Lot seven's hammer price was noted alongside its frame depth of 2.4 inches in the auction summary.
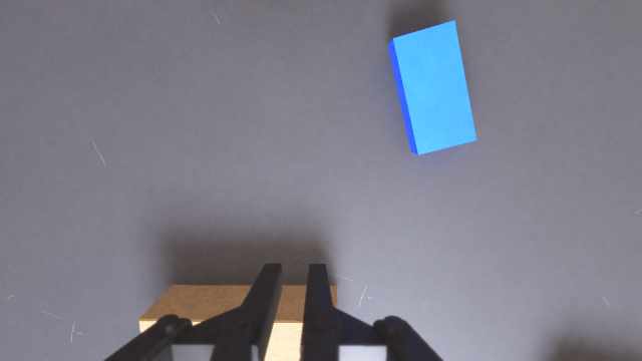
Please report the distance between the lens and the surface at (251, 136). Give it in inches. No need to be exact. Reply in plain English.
The distance from the camera to the surface at (251, 136) is 7 inches.
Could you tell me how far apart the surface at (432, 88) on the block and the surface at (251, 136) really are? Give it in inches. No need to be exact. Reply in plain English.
In the real scene, the surface at (432, 88) on the block and the surface at (251, 136) are separated by 4 inches, point to point.
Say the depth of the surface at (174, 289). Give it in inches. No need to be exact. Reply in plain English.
The range from the camera to the surface at (174, 289) is 8 inches.
